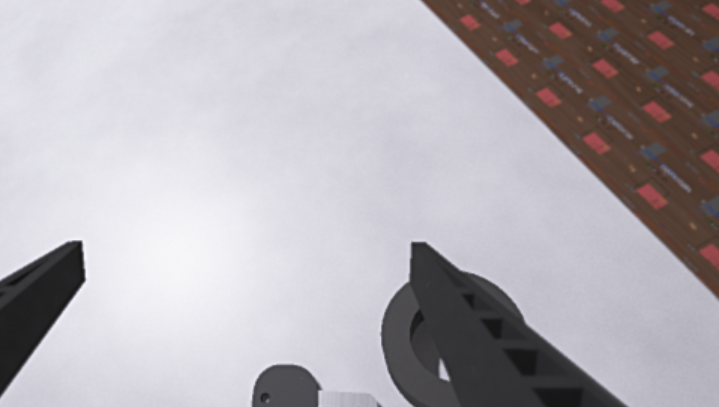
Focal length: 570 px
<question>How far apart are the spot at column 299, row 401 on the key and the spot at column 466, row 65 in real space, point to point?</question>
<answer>19.1 centimetres</answer>
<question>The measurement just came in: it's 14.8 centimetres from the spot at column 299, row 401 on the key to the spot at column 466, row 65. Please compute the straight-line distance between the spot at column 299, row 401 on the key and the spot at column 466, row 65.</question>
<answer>14.8 centimetres</answer>
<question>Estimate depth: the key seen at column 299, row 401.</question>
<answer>17.9 centimetres</answer>
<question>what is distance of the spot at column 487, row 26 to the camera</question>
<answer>117.2 centimetres</answer>
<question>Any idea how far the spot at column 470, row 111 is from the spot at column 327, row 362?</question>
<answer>11.1 centimetres</answer>
